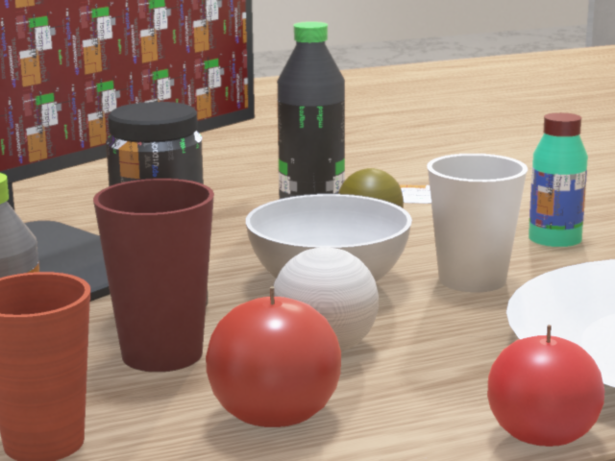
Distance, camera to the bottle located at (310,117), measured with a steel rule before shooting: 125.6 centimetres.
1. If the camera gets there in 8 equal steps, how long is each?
15.7 centimetres
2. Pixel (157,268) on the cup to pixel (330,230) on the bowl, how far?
29.5 centimetres
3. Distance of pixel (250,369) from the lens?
78.7 centimetres
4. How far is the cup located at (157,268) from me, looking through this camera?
87.9 centimetres
